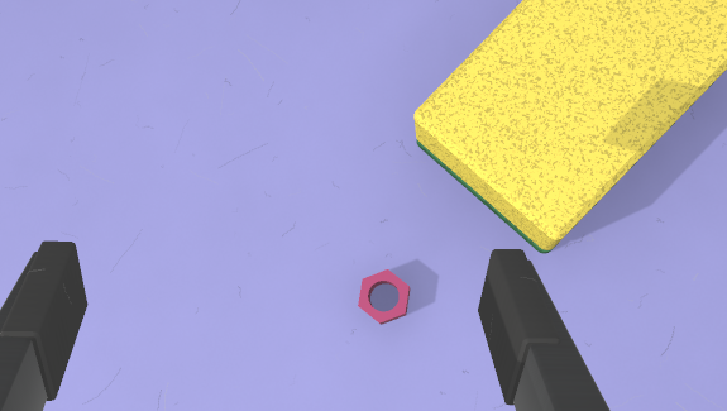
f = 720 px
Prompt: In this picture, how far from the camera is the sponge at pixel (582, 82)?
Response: 23.1 cm.

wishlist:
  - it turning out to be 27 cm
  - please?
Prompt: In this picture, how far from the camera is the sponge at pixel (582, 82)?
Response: 23.1 cm.

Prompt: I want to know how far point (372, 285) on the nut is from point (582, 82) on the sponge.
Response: 9.2 cm.

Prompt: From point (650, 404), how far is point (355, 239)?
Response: 11 cm.

